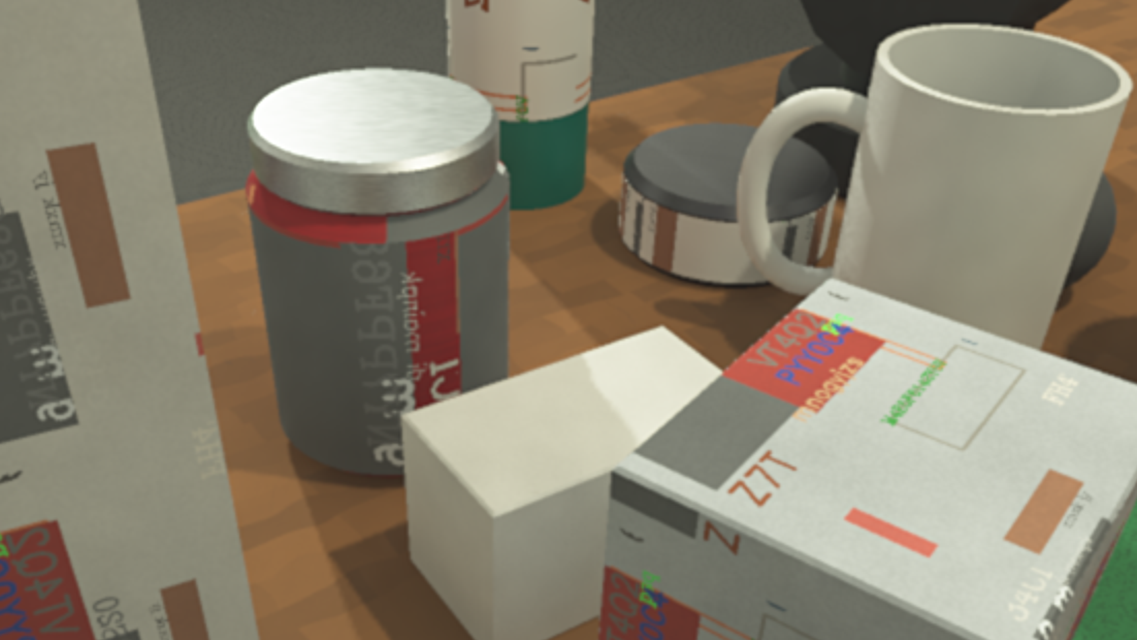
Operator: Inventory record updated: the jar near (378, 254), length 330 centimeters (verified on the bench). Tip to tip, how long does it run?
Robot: I think there's been a mix-up: it looks like 11.8 centimeters, not 330 centimeters.
